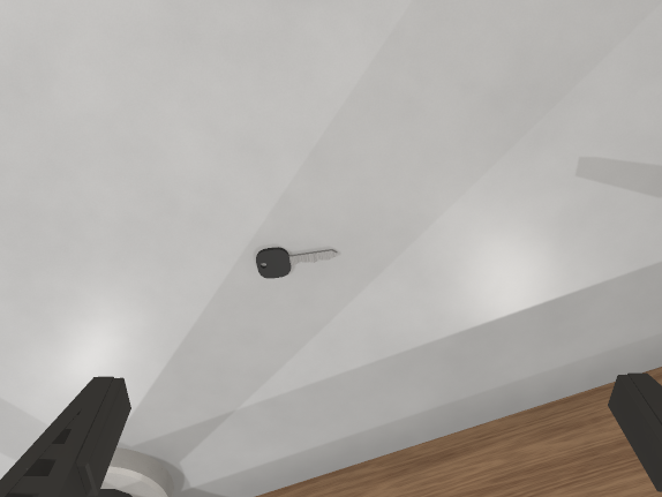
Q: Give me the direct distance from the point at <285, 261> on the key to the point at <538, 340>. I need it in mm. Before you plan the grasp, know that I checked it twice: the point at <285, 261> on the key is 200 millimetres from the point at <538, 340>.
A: 200 millimetres
